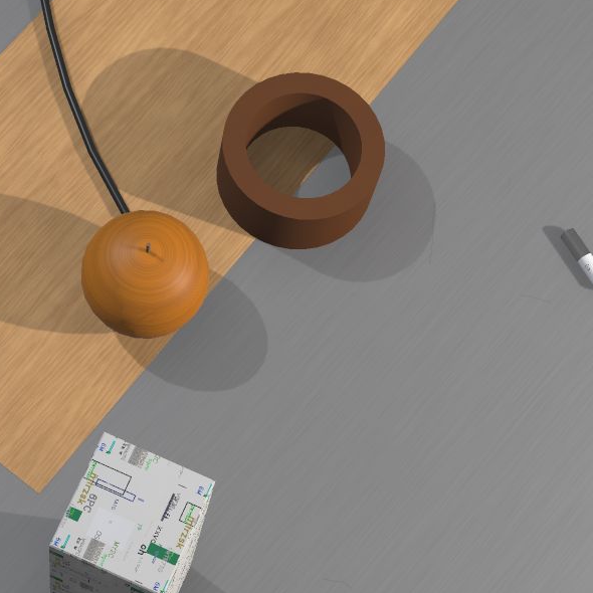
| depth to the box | 93 cm |
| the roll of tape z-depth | 121.3 cm |
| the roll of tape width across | 10.4 cm |
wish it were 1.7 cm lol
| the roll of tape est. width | 10.4 cm |
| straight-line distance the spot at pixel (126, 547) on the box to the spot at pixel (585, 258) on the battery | 43.5 cm |
